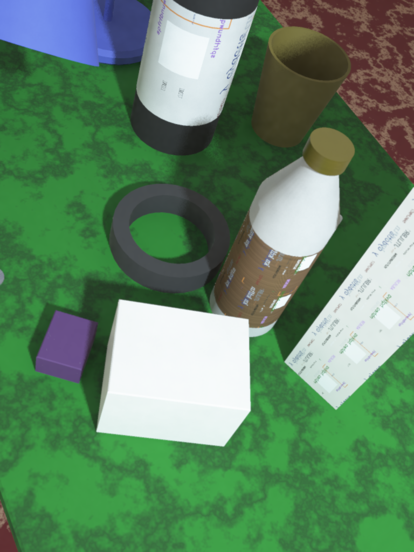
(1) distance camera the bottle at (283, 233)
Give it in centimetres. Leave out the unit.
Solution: 42
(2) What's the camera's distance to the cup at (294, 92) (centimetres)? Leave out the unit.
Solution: 61
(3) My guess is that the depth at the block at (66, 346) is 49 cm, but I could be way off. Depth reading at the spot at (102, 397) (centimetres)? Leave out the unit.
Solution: 44
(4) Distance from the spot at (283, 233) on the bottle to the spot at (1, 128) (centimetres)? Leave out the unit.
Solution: 32
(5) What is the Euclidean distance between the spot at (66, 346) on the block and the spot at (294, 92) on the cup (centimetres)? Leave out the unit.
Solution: 33
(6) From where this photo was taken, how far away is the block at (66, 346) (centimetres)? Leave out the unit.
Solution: 46
